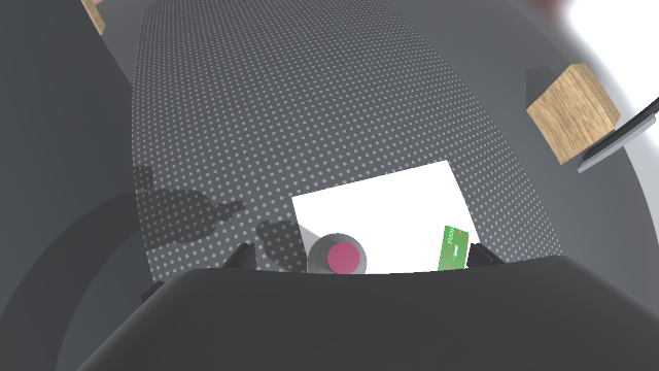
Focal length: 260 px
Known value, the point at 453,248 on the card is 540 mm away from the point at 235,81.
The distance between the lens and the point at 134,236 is 634 mm.
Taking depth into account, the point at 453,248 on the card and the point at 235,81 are 540 mm apart.
